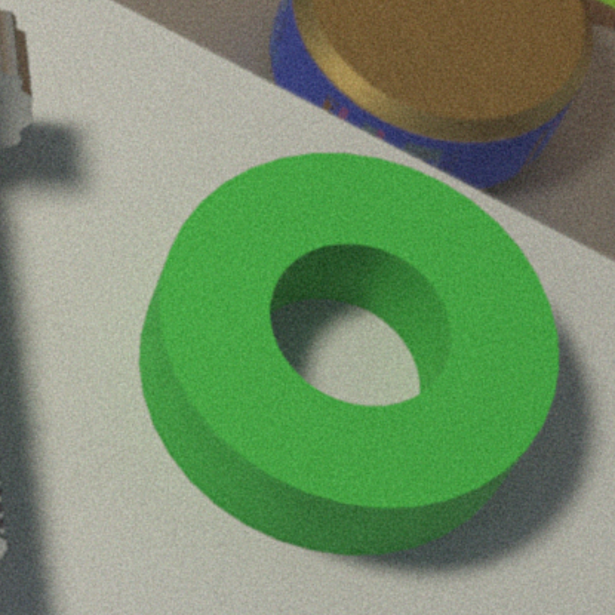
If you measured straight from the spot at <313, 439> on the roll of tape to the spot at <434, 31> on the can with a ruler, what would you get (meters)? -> roughly 0.28 m
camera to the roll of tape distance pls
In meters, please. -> Roughly 0.39 m.
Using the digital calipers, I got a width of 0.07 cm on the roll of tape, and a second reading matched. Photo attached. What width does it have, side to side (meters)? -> I think there's been a mix-up: it looks like 0.07 m, not 0.07 cm.
